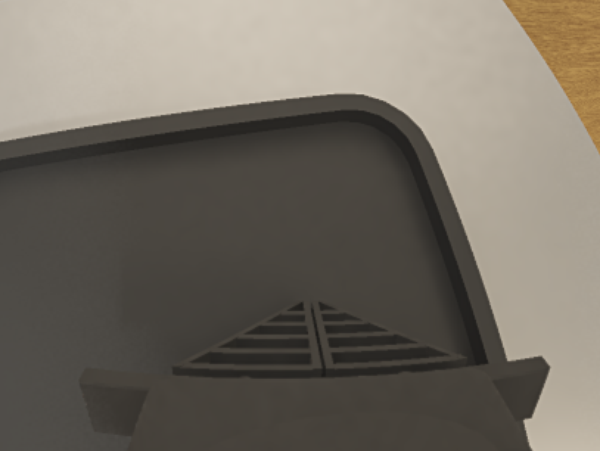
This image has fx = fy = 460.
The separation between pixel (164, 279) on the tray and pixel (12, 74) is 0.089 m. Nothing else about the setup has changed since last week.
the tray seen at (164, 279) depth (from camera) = 0.108 m
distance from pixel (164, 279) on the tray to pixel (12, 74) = 0.089 m
